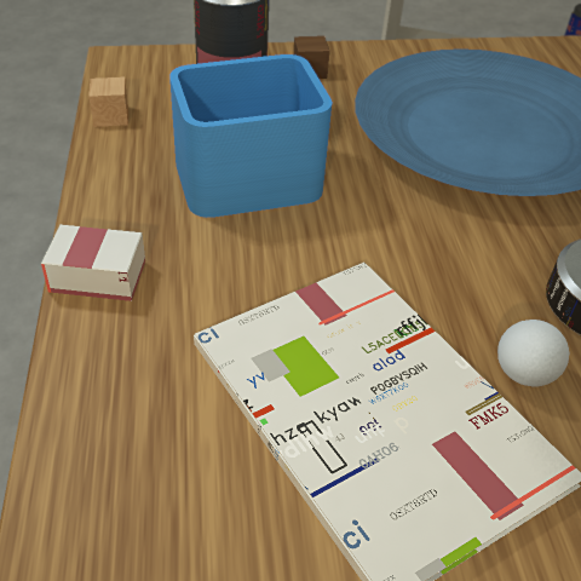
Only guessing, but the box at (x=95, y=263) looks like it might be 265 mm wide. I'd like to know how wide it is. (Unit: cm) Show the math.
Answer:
Distance from the camera ~ 53.7 cm
Edge pixels: (89, 295), (96, 229)
Size in the image = sqrt((96 - 89)**2 + (295 - 229)**2) = 66 px
Focal length ~ 740 px
True size = distance from the camera * size in the image / focal length = 53.7 * 66 / 740 = 4.8 cm
